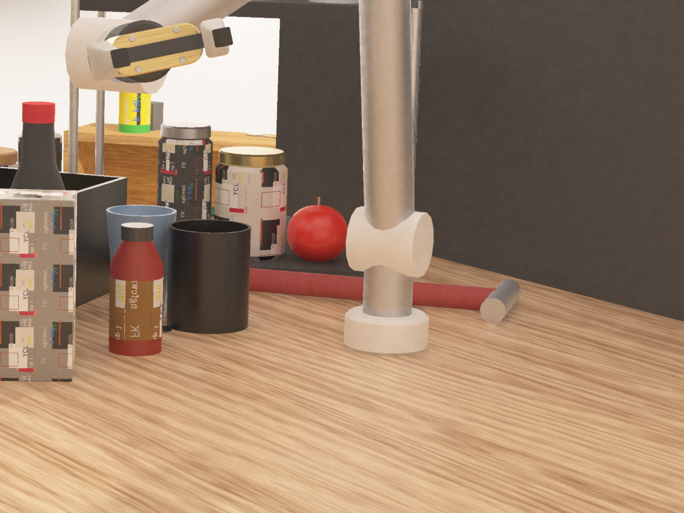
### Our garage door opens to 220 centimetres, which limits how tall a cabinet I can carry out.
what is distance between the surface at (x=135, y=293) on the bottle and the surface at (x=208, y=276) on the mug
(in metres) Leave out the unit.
0.12

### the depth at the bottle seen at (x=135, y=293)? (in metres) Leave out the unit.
1.78

